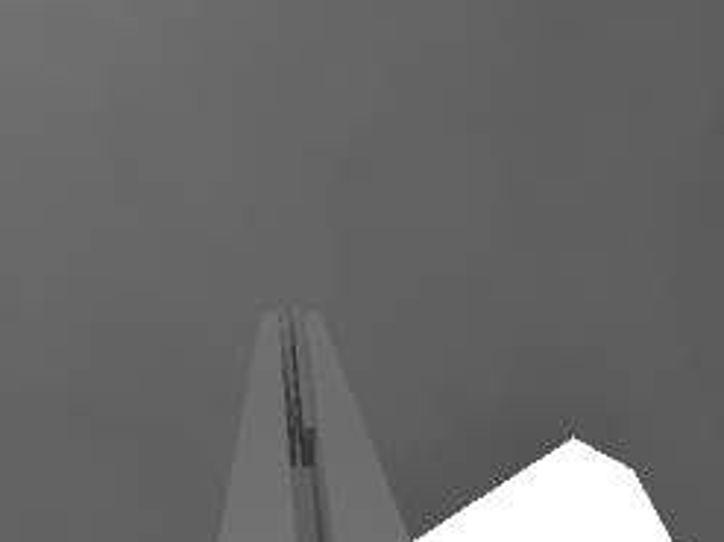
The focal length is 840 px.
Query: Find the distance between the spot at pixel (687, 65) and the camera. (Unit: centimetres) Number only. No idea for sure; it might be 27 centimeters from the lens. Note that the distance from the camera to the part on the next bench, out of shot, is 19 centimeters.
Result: 30
